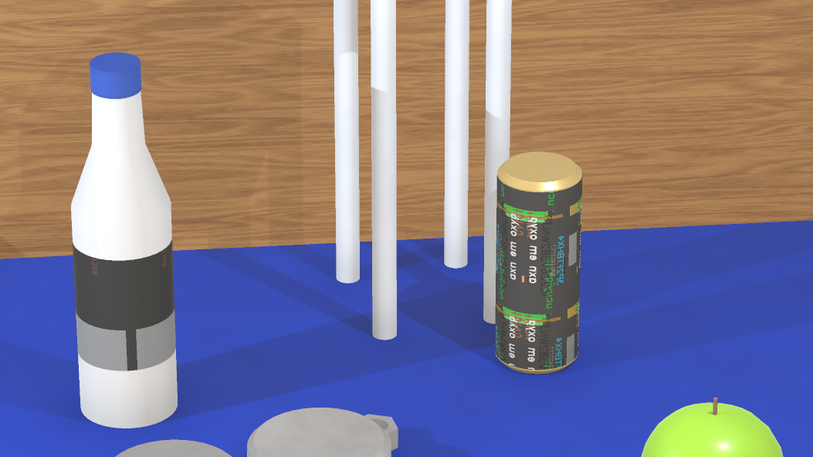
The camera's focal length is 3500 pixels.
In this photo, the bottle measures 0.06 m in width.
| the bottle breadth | 0.06 m |
